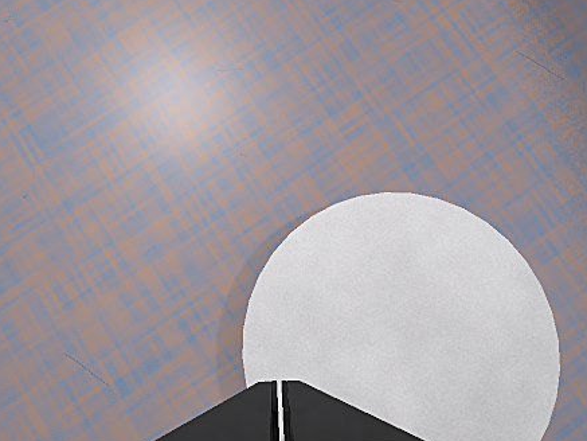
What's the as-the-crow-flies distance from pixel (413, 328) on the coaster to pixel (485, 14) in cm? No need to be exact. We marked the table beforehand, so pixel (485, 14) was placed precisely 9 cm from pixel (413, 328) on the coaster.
9 cm
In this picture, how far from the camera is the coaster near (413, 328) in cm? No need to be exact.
14 cm
